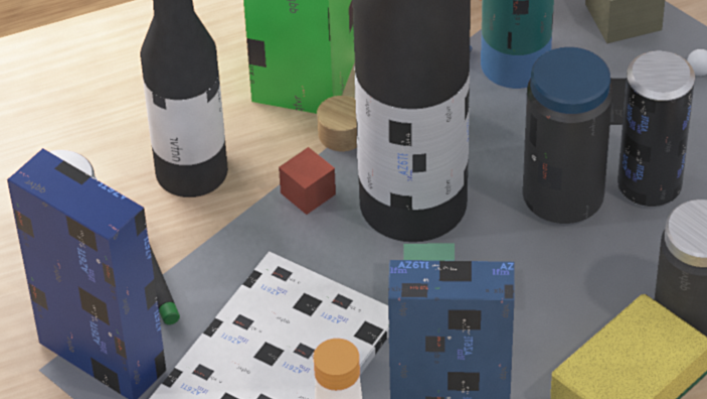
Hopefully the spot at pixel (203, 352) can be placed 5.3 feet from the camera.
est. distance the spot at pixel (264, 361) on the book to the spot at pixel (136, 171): 0.8 feet
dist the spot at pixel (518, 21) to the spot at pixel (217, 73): 0.9 feet
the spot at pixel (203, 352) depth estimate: 6 feet
